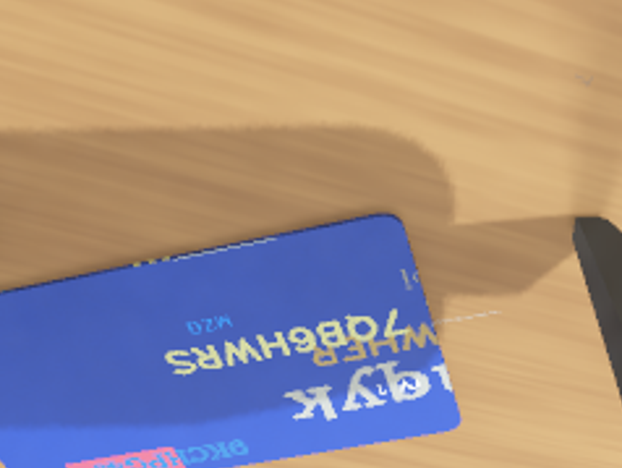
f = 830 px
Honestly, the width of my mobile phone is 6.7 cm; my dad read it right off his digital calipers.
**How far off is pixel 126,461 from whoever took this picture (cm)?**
16.3 cm

